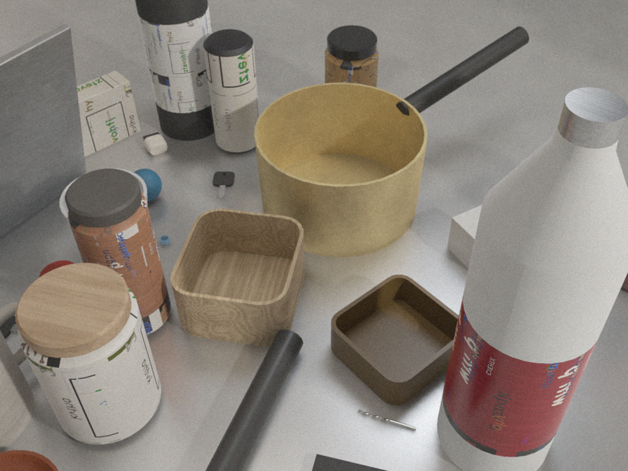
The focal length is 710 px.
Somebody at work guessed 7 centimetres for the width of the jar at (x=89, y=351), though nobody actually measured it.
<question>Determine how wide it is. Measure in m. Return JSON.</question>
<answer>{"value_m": 0.082}</answer>
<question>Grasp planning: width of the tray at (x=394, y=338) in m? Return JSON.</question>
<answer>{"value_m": 0.095}</answer>
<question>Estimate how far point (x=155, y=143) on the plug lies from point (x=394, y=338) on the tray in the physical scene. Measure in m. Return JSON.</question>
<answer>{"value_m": 0.374}</answer>
